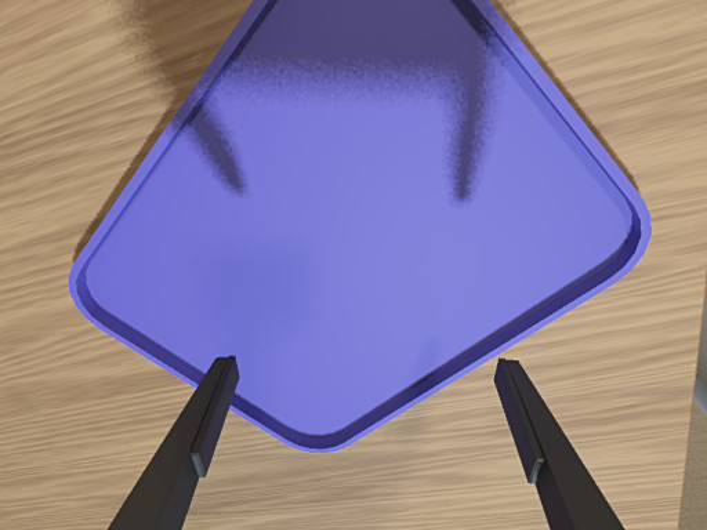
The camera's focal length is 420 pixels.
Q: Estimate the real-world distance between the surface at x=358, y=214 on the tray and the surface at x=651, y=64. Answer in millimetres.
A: Roughly 118 mm.
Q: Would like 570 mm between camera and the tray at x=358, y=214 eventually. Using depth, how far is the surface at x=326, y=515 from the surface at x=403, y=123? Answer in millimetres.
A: Roughly 288 mm.
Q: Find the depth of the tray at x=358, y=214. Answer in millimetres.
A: Roughly 182 mm.
